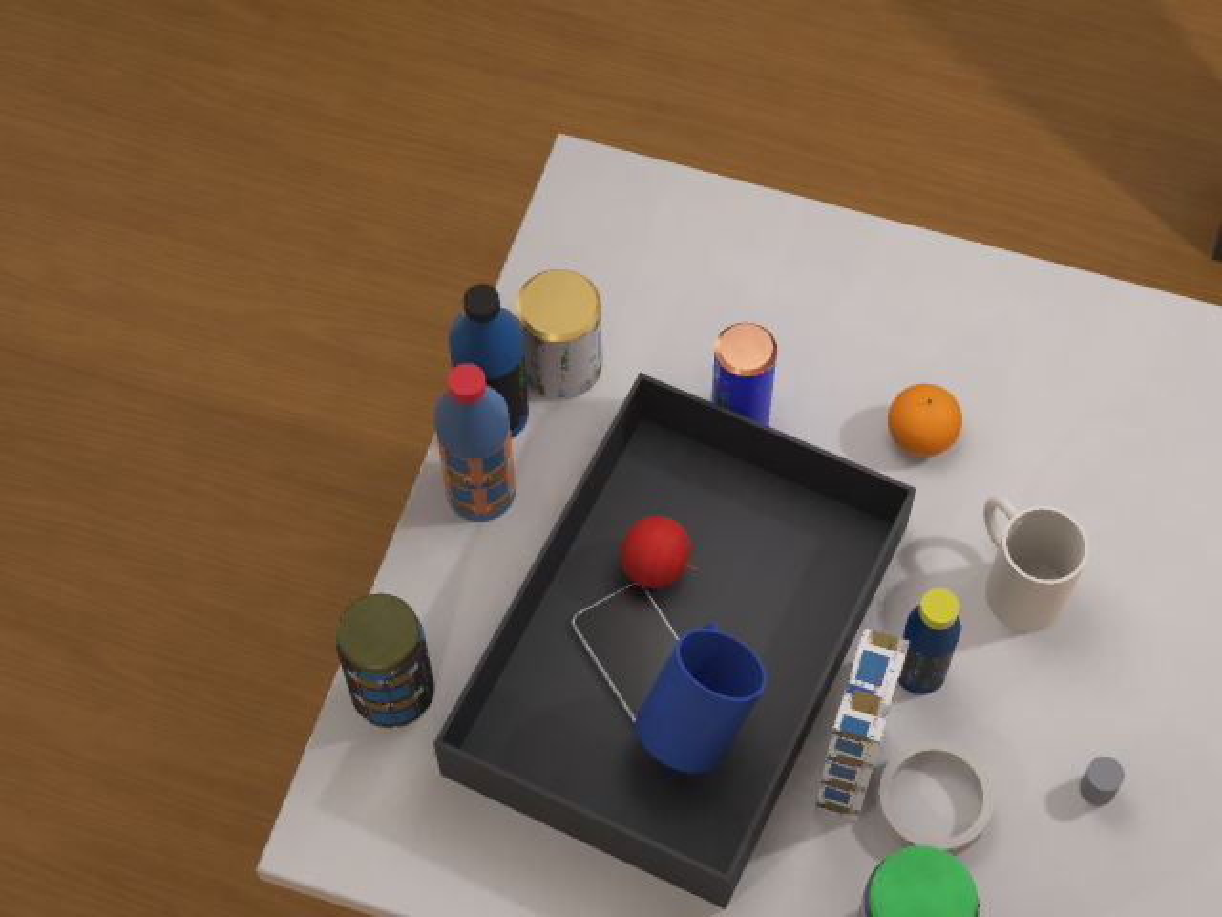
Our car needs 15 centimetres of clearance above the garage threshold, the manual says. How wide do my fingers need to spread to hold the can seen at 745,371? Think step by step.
Depth ≈ 185.6 cm
Edge pixels: (714, 368), (775, 376)
Size in the image = √((775 - 714)² + (376 - 368)²) = 62 px
Focal length ≈ 2200 px
Actual size = depth · size in the image / focal length = 185.6 · 62 / 2200 = 5.2 cm
